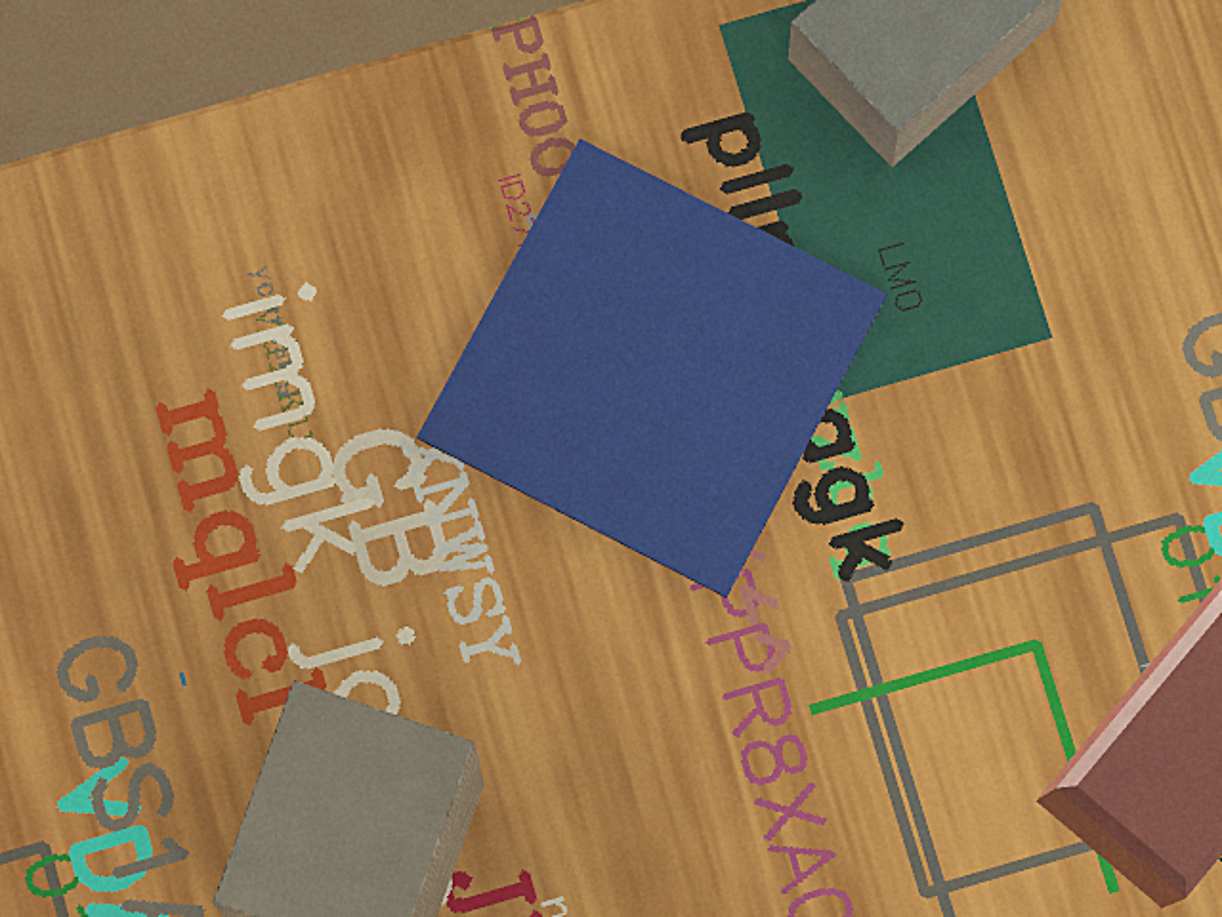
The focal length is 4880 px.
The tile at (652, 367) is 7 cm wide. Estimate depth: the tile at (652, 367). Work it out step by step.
True size = 7.0 cm (as stated)
Edges: (499, 285), (804, 447)
Apparent size = √((804 − 499)² + (447 − 285)²) = 345 px
Distance from the camera = focal length × true size / apparent size = 4880 × 7.0 / 345 = 99.0 cm
